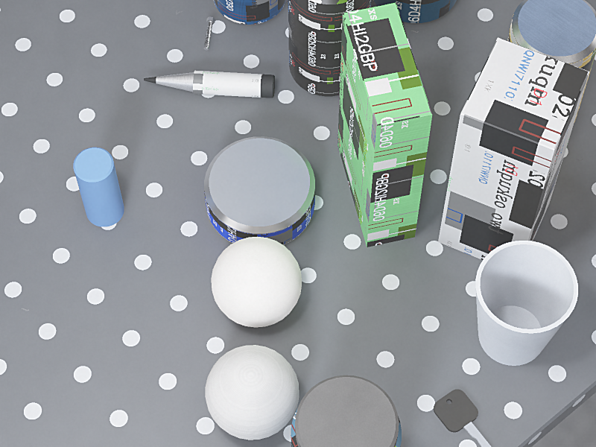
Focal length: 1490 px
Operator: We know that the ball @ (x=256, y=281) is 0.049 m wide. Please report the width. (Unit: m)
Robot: 0.049
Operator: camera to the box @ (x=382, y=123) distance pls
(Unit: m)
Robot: 0.744
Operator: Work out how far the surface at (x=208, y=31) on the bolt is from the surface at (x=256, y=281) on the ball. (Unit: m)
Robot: 0.202
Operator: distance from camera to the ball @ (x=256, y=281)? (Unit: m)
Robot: 0.802
